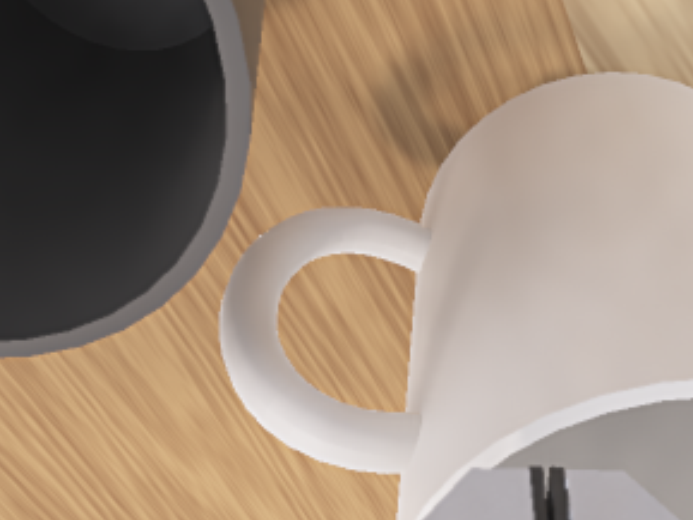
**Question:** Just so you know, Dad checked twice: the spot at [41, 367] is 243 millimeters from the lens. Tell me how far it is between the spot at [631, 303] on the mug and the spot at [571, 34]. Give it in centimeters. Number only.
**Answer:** 8.3

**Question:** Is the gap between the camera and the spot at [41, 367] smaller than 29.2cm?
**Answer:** Yes.

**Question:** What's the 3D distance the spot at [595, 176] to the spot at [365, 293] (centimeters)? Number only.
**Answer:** 8.3

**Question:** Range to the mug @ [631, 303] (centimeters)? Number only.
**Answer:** 11.8

